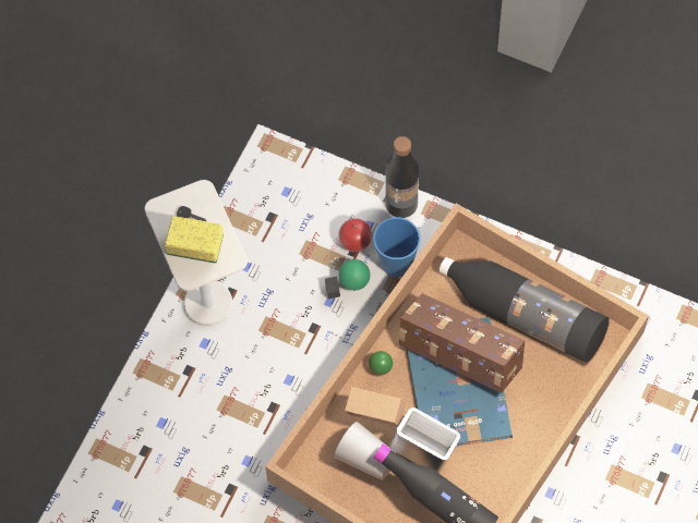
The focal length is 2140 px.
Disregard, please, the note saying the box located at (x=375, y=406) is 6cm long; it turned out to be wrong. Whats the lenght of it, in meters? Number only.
0.1
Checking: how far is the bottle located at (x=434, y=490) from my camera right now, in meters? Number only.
3.59
